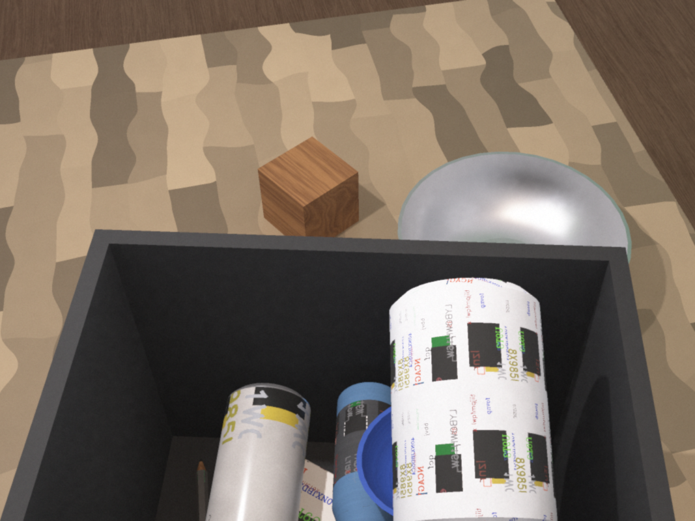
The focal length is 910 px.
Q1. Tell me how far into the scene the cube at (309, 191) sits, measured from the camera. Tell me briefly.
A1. The cube at (309, 191) sits 759 millimetres from the camera.

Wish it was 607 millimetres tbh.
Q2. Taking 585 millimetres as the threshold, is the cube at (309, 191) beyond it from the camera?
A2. yes

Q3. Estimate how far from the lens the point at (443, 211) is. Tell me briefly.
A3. The depth at the point at (443, 211) is 794 millimetres.

